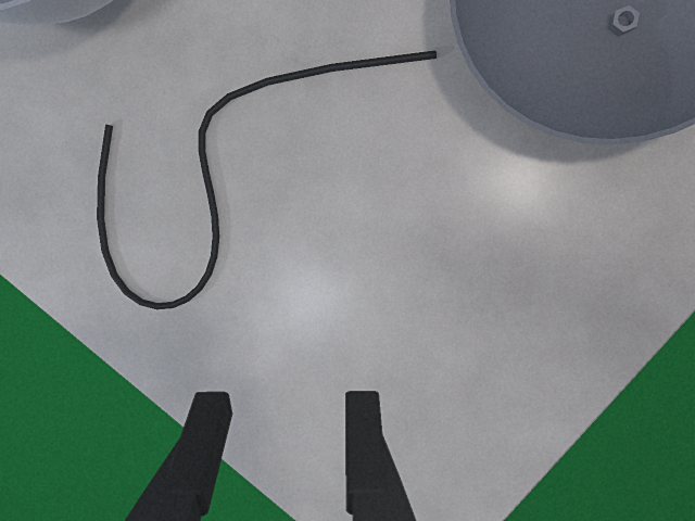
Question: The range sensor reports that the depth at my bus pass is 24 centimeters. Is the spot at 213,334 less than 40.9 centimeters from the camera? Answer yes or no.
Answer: Yes

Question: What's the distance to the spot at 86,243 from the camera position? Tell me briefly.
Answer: Relative to the camera, the spot at 86,243 sits at a depth of 33.3 centimeters.

